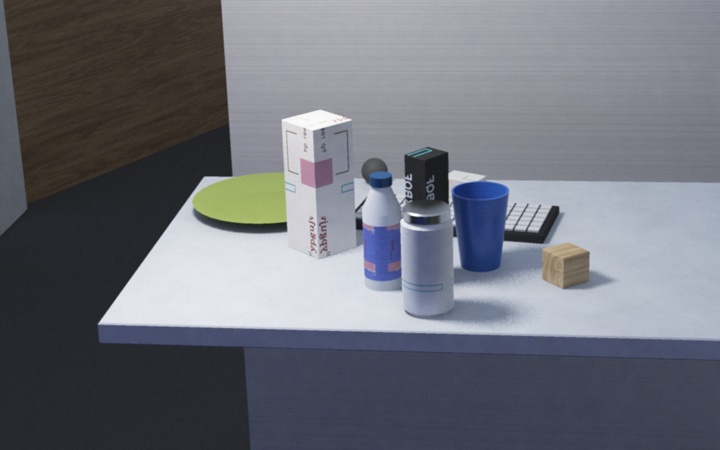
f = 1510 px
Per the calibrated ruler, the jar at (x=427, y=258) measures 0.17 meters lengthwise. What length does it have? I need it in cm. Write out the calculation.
Physical size = 17.0 cm, as given
So the length is 17.0 cm.
